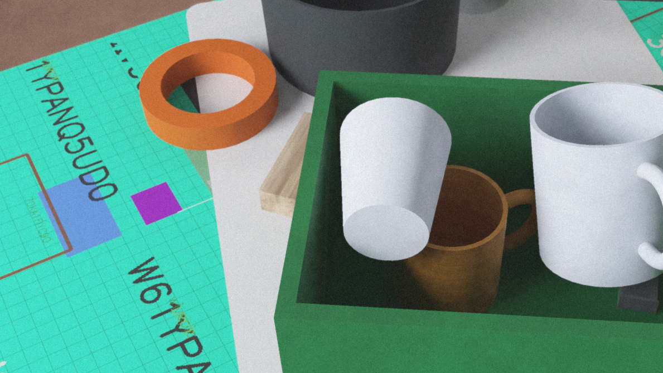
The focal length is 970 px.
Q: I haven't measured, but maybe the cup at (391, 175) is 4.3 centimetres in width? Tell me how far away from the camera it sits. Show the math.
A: Physical size ≈ 5.9 cm
Endpoints: (342, 178), (442, 178)
Size in pixels = 442 − 342 = 100 px
Distance from the camera = focal length × physical size ÷ size in pixels = 970 × 5.9 ÷ 100 = 57.2 cm
